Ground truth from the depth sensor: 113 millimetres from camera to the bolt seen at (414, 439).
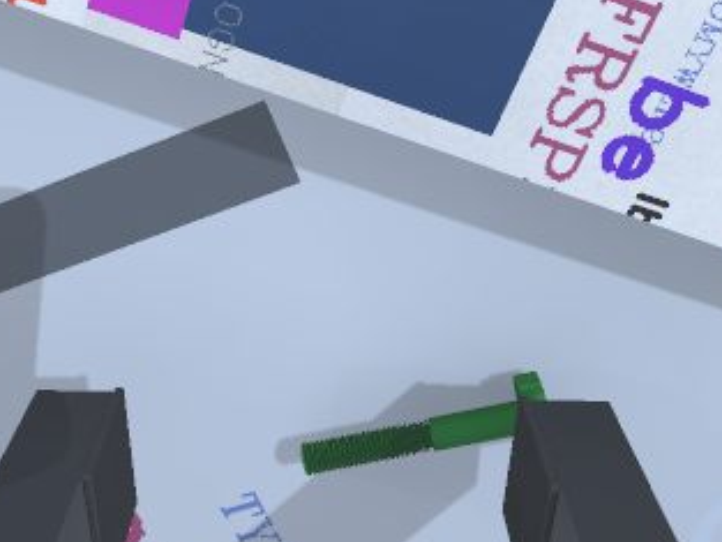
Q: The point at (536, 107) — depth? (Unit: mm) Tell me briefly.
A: 80 millimetres from the camera.
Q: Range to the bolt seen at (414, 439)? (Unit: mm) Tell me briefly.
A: Based on your figure, 113 millimetres.
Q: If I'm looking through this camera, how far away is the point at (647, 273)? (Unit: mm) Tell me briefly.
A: The depth is 110 millimetres.
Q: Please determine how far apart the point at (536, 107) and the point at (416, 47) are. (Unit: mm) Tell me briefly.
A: I get 14 millimetres.
